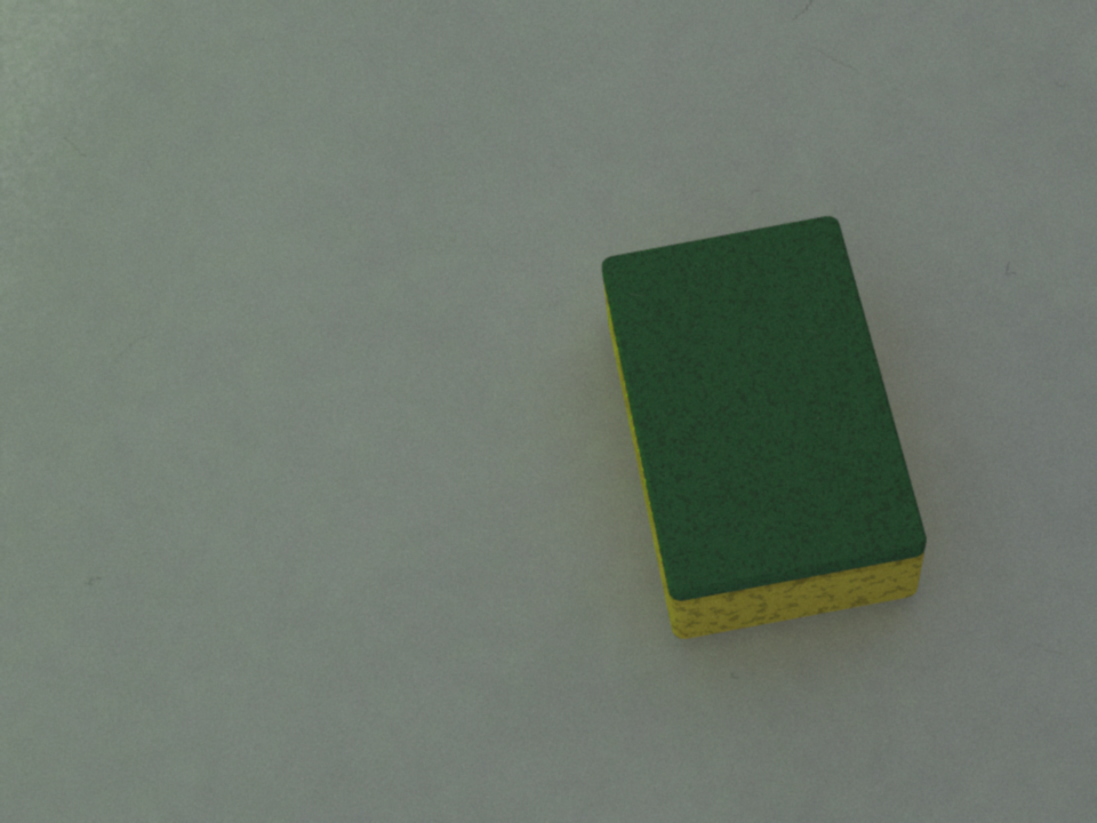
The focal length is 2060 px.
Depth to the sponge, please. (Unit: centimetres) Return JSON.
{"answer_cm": 52.4}
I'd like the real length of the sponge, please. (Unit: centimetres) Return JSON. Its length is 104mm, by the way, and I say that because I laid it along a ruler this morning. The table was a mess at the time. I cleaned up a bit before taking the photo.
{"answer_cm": 10.4}
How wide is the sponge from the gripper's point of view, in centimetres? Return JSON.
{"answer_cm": 6.6}
